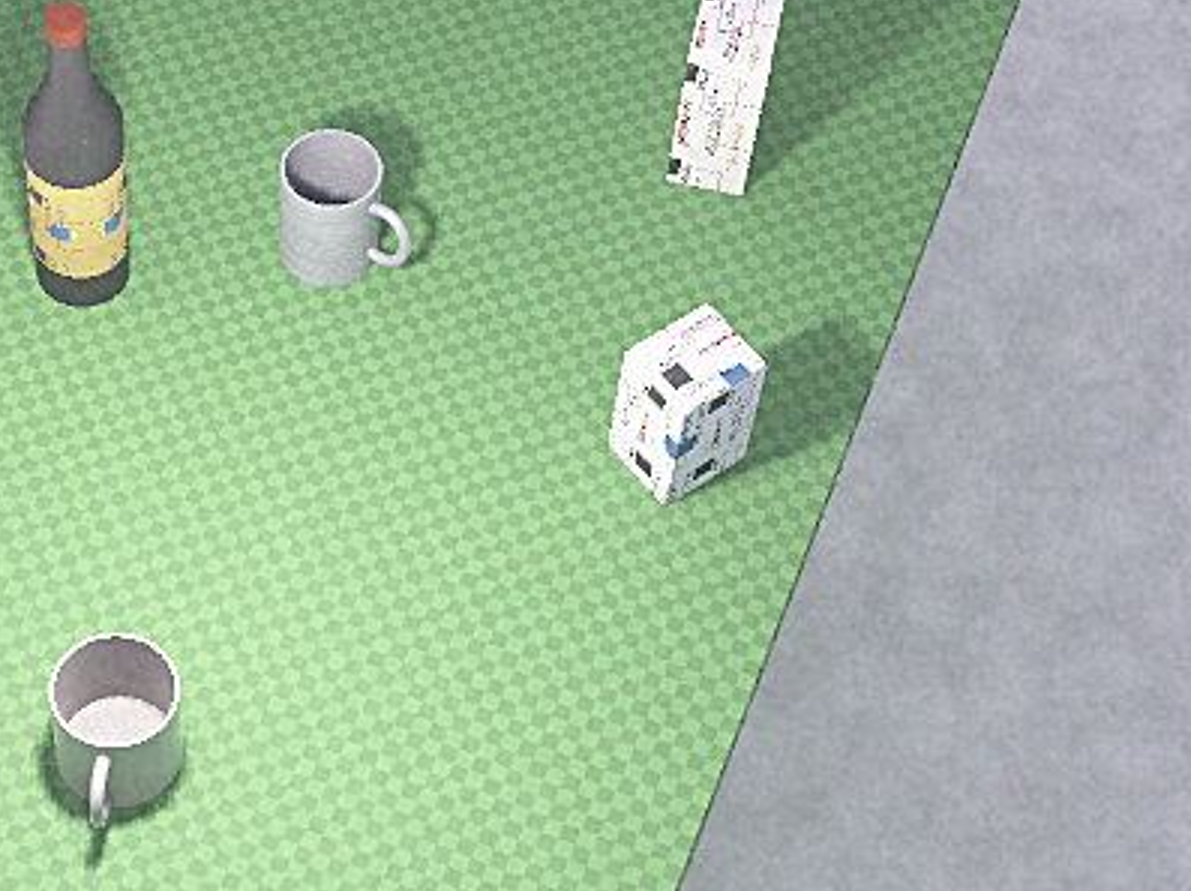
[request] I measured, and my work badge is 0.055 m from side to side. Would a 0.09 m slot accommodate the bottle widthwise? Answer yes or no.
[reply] yes
